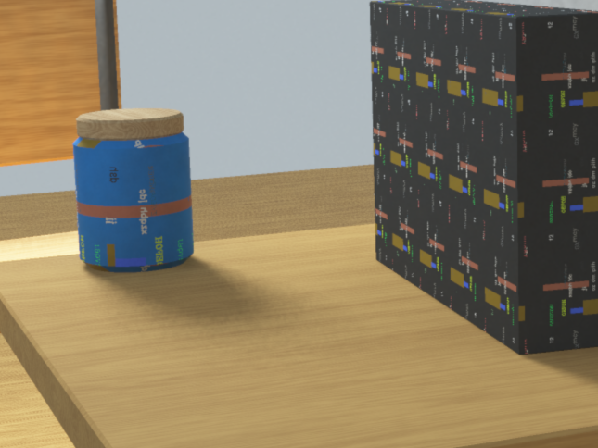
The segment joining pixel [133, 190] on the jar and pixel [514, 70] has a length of 353mm.
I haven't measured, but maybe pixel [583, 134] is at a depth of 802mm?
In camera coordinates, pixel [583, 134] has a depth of 830mm.
